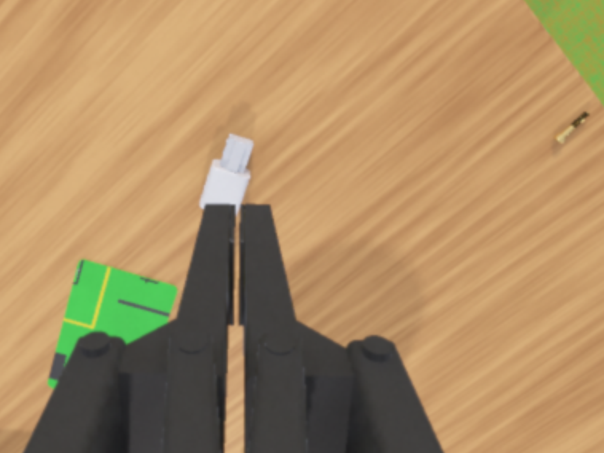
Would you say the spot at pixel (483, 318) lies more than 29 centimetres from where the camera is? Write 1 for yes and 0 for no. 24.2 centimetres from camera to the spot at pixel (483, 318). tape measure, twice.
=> 0
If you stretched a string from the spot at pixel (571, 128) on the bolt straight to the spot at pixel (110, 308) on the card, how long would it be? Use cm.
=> About 19.5 centimetres
